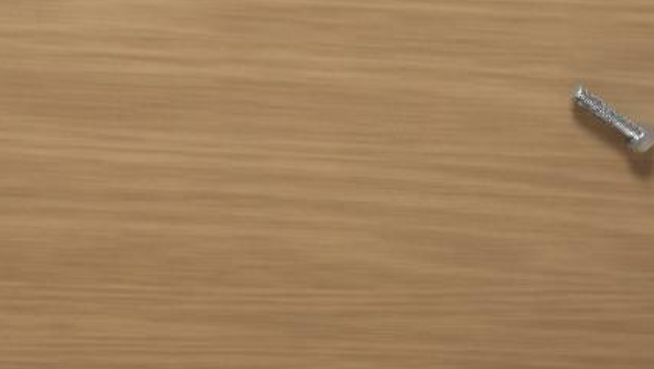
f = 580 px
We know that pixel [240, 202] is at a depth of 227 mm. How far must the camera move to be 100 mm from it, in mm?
Going by the figure you gave, it's 127 mm.
